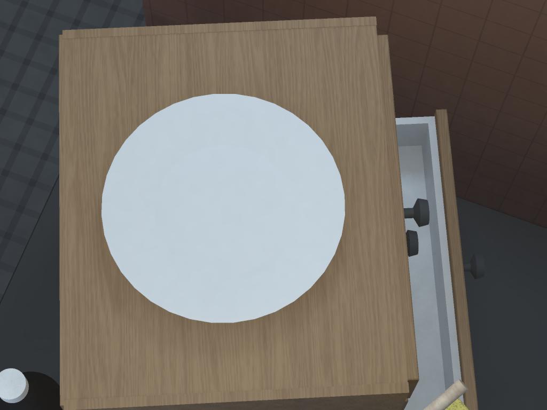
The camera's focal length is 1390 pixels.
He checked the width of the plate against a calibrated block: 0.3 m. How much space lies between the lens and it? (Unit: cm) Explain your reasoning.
Real size = 30.0 cm, as given
Endpoints: (101, 208), (344, 208)
Apparent size = 344 − 101 = 243 px
Depth = focal length × real size / apparent size = 1390 × 30.0 / 243 = 171.6 cm
